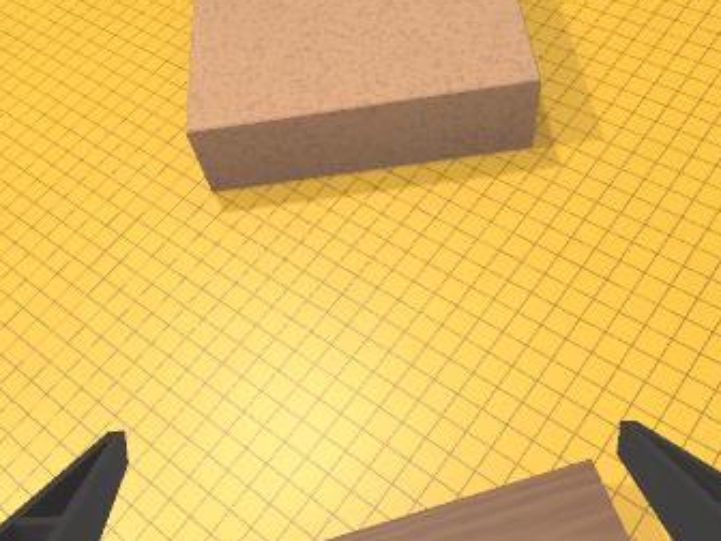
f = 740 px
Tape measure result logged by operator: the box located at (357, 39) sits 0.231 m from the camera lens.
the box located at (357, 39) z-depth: 0.231 m
